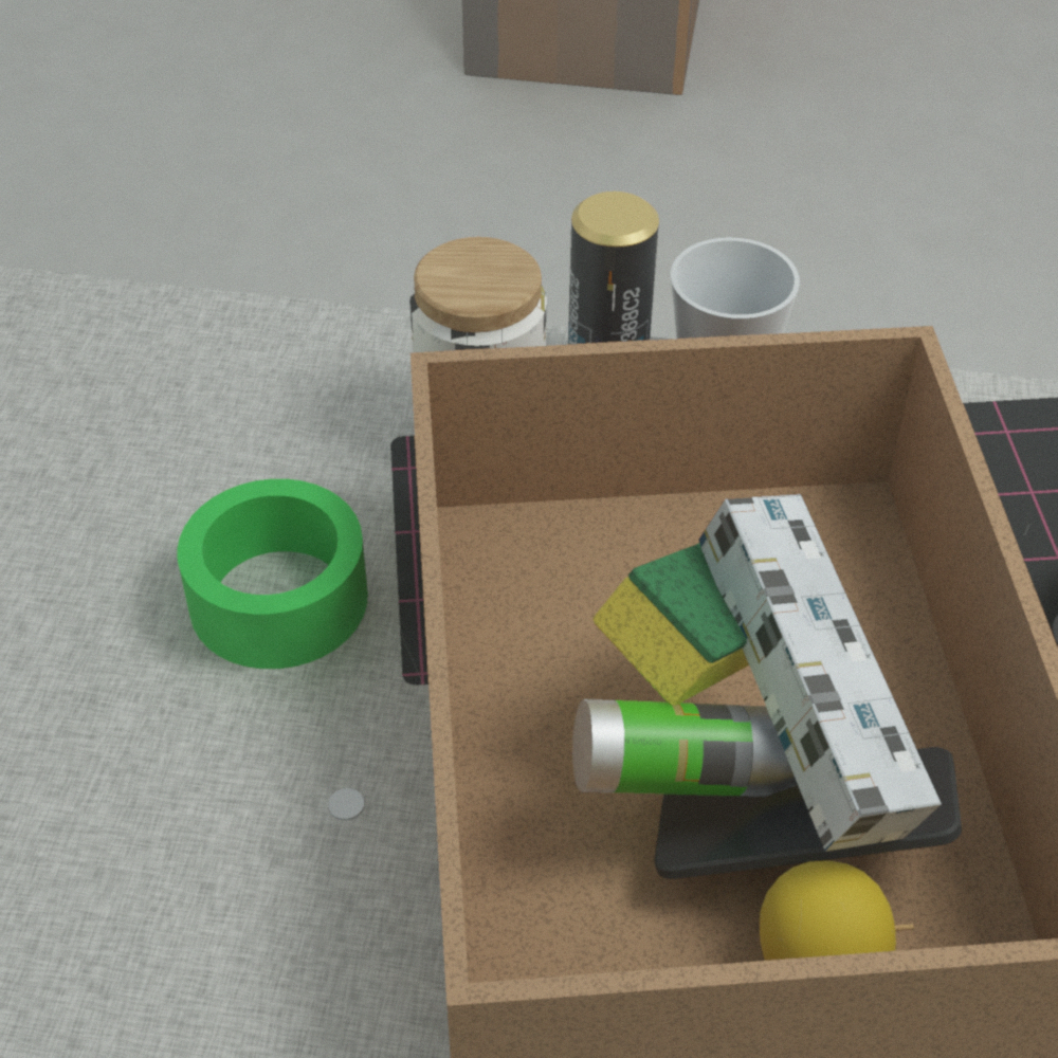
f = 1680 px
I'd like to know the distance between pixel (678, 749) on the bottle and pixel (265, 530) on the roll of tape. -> 32 cm
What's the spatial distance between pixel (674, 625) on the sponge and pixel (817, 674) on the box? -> 7 cm
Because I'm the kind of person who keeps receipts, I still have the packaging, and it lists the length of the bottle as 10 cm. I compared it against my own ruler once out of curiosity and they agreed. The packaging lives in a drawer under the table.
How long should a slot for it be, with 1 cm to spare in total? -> 11 cm
